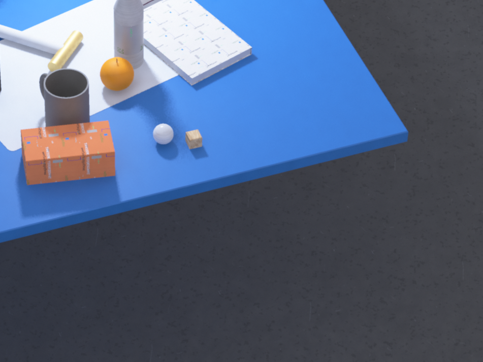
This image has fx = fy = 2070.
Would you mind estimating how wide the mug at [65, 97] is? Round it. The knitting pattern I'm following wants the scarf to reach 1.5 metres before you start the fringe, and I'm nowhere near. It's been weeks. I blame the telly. about 0.1 metres
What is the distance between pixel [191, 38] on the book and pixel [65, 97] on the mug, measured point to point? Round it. about 0.3 metres
